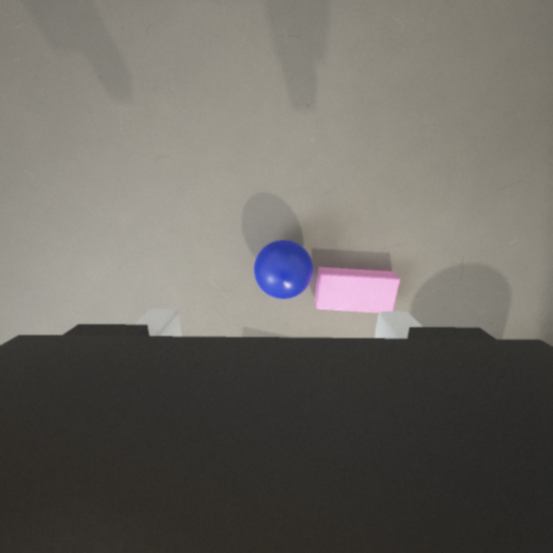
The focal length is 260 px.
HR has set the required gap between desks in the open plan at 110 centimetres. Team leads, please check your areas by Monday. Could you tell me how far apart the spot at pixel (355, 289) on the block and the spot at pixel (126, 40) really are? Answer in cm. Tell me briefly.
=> Close to 22 centimetres.
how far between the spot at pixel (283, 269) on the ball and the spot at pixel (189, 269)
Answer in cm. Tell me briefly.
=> Close to 9 centimetres.
